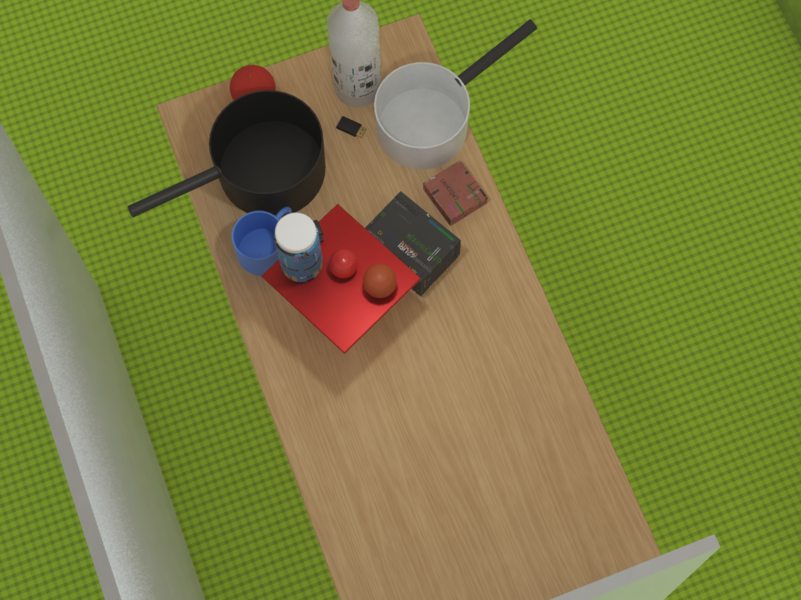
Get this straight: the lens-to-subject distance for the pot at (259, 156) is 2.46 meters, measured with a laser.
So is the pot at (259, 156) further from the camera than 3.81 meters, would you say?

No.

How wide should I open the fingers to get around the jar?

0.06 meters.

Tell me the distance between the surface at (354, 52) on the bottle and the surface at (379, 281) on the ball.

0.37 meters.

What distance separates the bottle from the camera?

2.31 meters.

